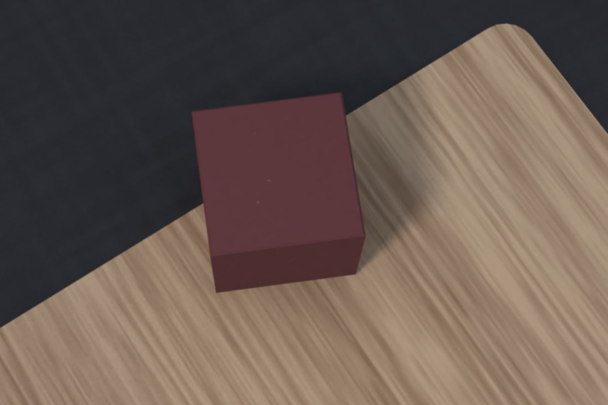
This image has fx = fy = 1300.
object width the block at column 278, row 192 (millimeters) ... 41
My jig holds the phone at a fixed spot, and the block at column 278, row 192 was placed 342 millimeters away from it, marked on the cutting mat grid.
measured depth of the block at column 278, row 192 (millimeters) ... 342
